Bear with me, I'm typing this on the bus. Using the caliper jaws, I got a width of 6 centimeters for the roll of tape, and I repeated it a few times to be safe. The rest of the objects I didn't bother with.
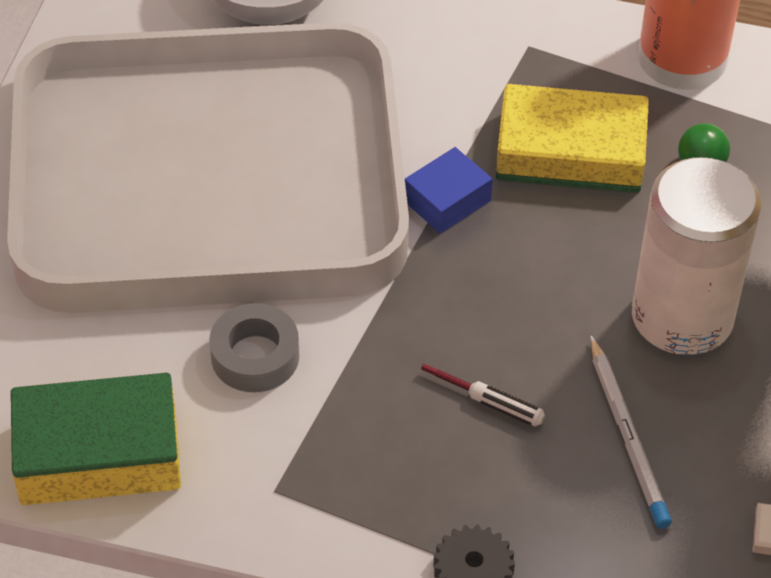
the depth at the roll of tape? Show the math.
Actual size ≈ 6.0 cm, as given
Edge pixels: (210, 347), (298, 347)
Apparent size = 298 - 210 = 88 px
Focal length ≈ 2040 px
Distance from the camera = focal length · actual size / apparent size = 2040 · 6.0 / 88 = 139.1 cm
